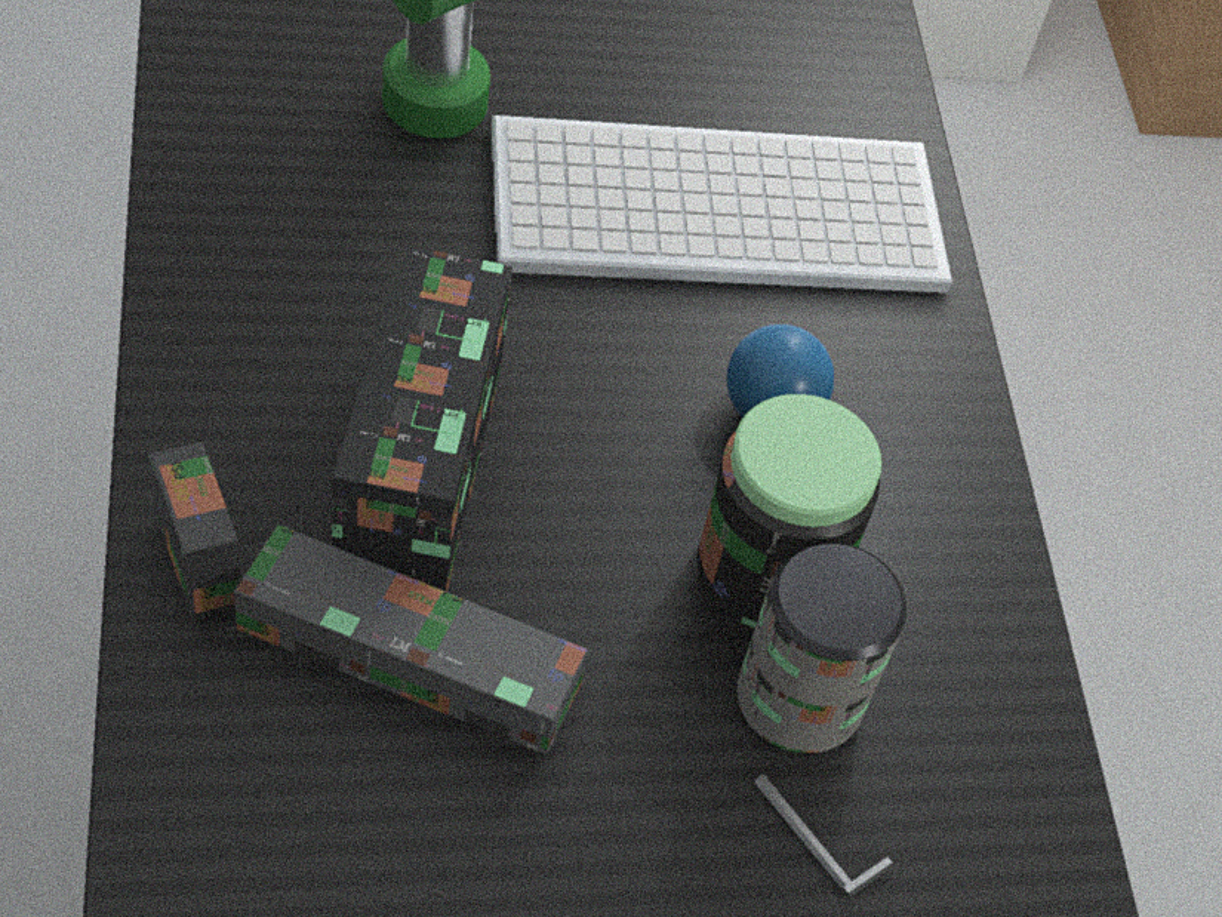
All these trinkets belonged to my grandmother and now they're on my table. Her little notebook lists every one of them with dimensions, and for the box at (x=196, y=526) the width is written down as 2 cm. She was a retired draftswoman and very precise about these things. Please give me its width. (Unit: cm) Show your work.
True span = 2.0 cm (from the question)
Answer: 2.0 cm
